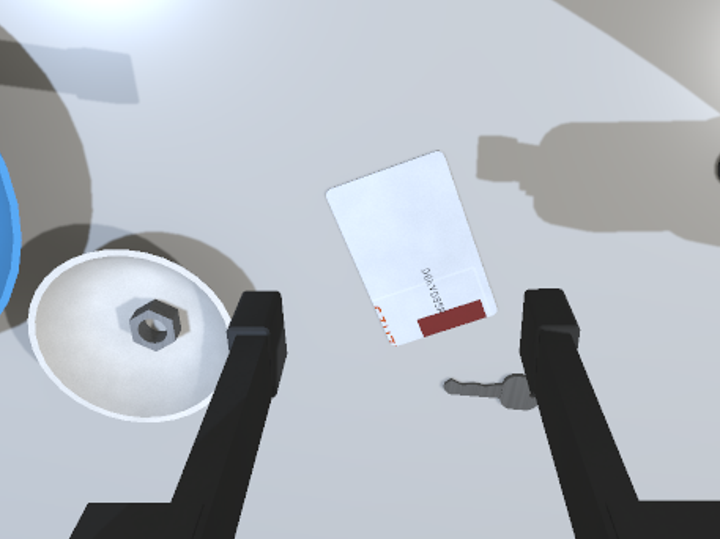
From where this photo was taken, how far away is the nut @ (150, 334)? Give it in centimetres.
The range from the camera to the nut @ (150, 334) is 31.5 centimeters.
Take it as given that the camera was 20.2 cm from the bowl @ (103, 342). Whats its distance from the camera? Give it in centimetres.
The depth of the bowl @ (103, 342) is 20.2 centimeters.
